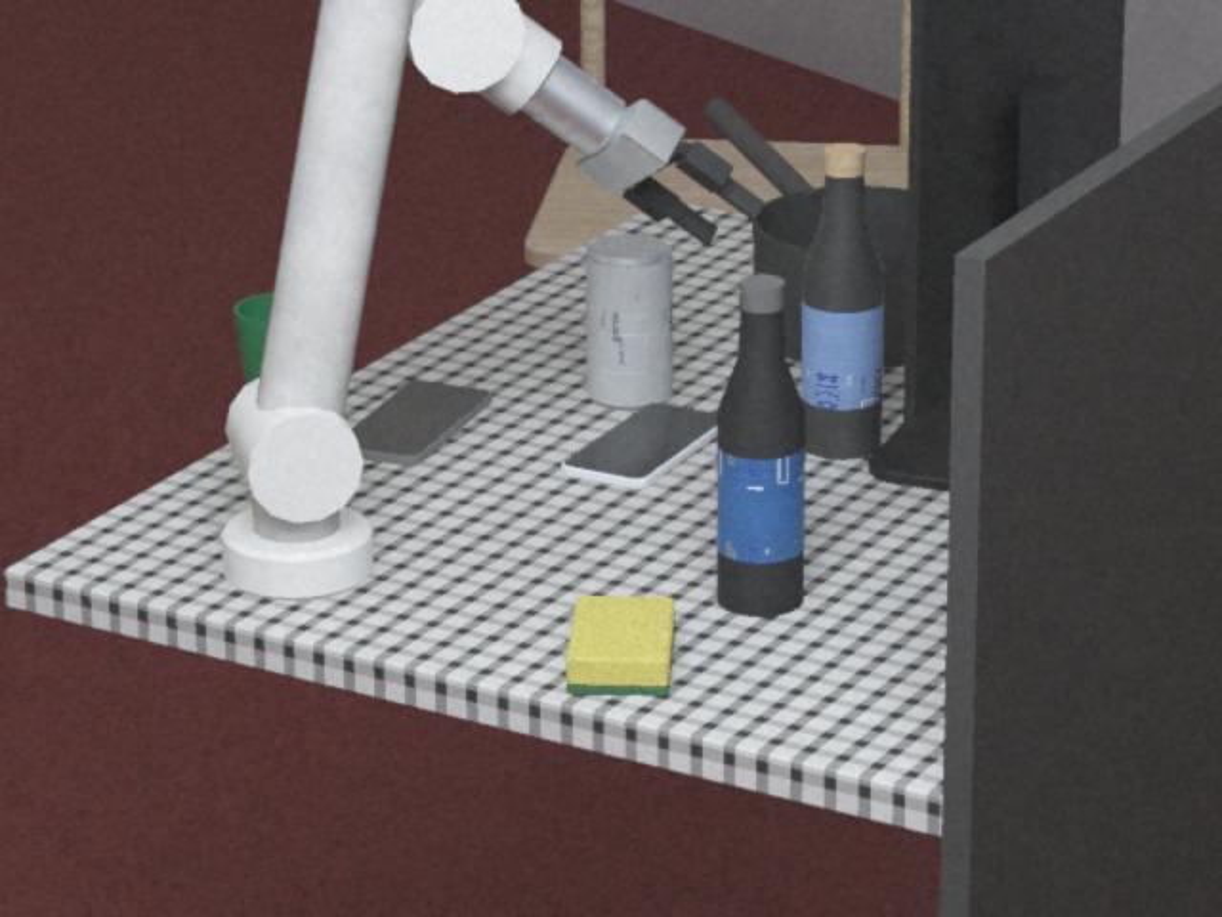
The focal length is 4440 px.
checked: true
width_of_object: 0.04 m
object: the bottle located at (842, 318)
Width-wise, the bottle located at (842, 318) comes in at 0.04 m.
